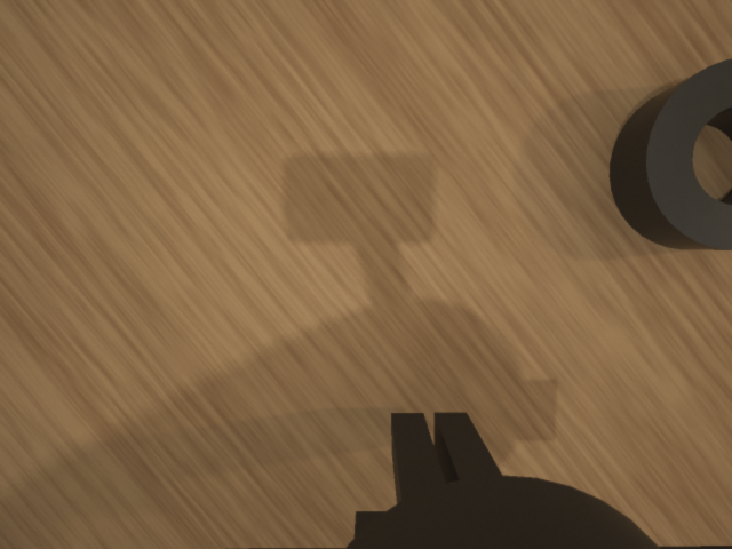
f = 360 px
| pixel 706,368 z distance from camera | 139 mm |
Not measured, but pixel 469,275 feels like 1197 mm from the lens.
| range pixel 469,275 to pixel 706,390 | 102 mm |
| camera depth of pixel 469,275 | 140 mm |
